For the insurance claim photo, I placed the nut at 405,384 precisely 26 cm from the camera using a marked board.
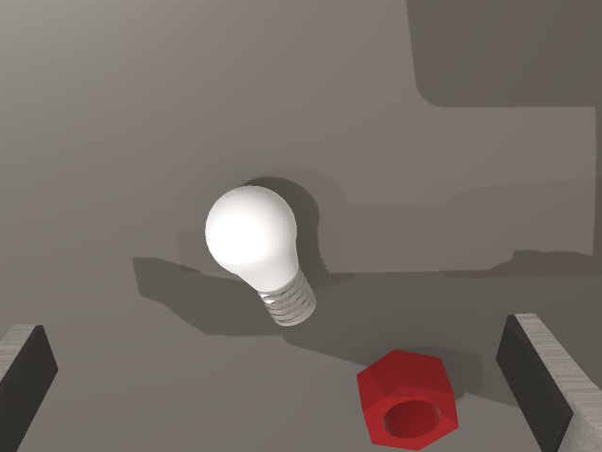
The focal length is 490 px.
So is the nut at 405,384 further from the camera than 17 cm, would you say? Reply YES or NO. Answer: YES.
